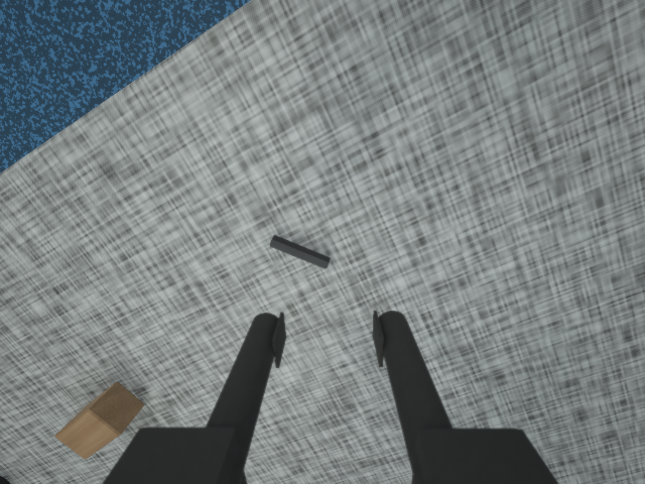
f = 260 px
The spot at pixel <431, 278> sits 168 millimetres from the camera.
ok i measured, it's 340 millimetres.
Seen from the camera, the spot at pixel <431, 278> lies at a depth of 340 millimetres.
